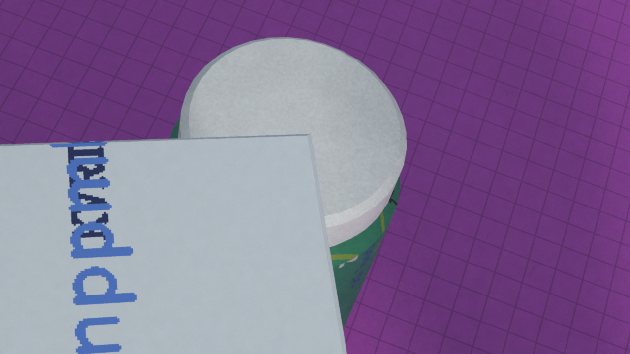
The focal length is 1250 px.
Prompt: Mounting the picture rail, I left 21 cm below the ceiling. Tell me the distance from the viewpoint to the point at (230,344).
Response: 17.4 cm.

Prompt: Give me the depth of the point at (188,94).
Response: 30.2 cm.

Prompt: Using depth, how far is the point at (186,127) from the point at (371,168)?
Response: 4.5 cm.

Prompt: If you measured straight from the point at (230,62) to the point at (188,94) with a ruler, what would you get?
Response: 1.4 cm.

